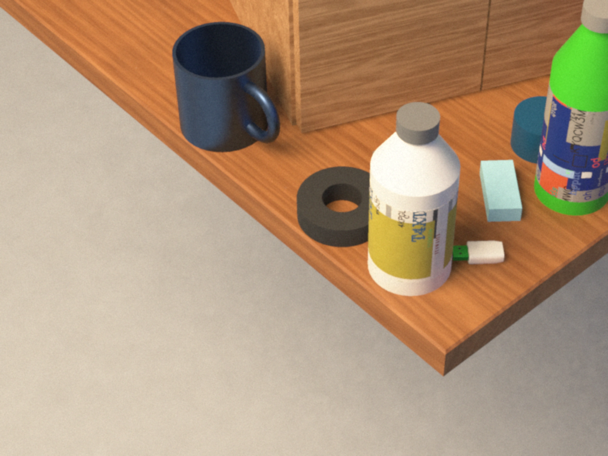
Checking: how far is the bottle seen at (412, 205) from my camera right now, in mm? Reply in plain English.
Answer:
About 932 mm.
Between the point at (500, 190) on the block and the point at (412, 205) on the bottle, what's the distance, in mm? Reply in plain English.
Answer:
Just about 150 mm.
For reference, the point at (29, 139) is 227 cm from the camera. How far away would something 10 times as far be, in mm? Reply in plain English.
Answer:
It works out to 22700 mm.
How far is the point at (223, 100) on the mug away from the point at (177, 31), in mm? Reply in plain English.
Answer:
It comes to 171 mm.
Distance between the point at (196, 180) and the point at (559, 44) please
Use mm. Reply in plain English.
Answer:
Straight line: 1177 mm.
